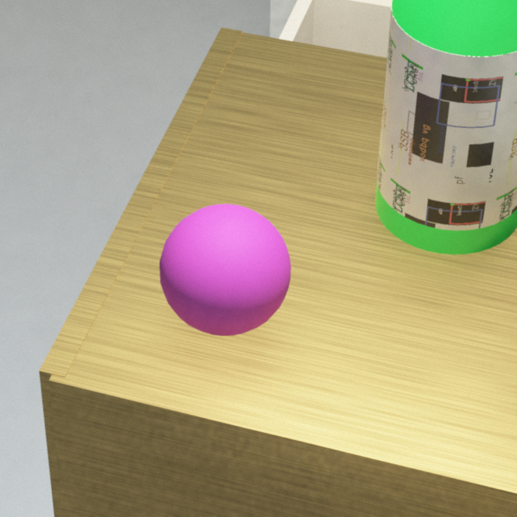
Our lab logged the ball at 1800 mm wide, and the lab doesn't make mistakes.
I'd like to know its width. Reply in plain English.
I think there's been a mix-up: it looks like 56 mm, not 1800 mm.
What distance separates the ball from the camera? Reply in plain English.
Somewhere near 702 mm.
